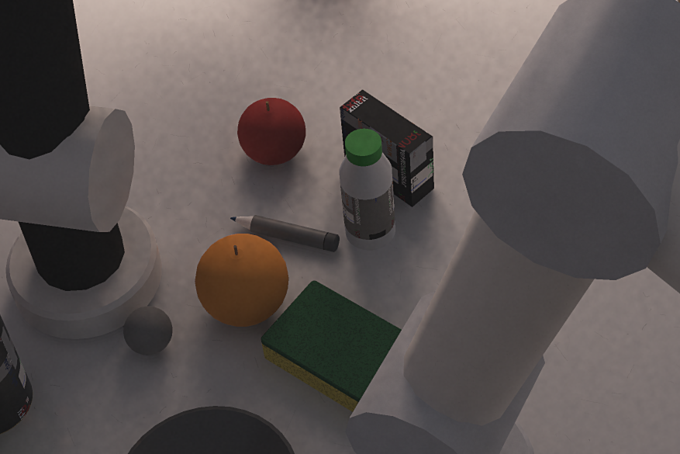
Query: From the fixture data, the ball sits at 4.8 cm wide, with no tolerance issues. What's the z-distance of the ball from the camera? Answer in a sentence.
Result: It's 135.9 cm away.
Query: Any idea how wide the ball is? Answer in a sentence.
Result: That's given as 4.8 cm.
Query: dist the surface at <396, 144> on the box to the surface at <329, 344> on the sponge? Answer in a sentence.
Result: It comes to 23.1 cm.
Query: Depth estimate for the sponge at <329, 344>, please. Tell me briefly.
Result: 135 cm from the camera.
